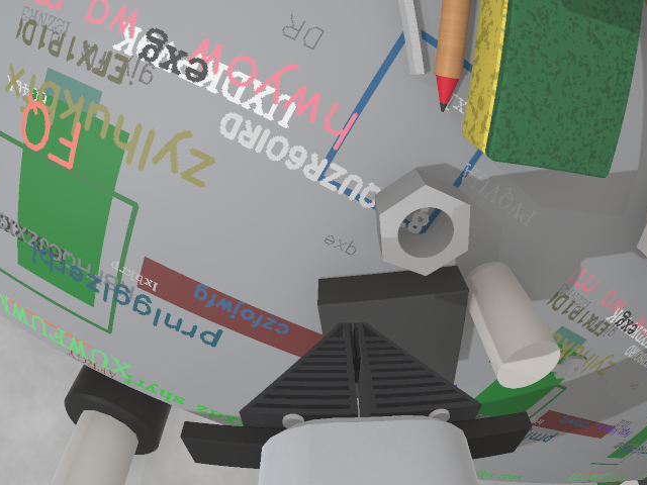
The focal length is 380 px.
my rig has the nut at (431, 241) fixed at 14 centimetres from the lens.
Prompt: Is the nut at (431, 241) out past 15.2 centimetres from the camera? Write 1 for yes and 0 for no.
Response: 0

